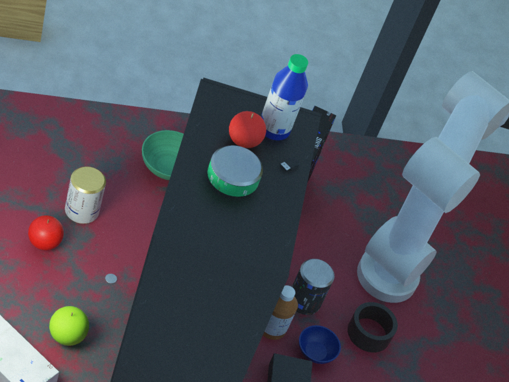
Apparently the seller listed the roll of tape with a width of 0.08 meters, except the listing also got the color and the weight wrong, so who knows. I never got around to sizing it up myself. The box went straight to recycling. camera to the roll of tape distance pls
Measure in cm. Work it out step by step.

Physical span ~ 9.4 cm
Edge pixels: (352, 316), (392, 337)
Span in the image = sqrt((392 - 352)**2 + (337 - 316)**2) = 45 px
Focal length ~ 1220 px
Depth = focal length * physical span / span in the image = 1220 * 9.4 / 45 = 254.8 cm
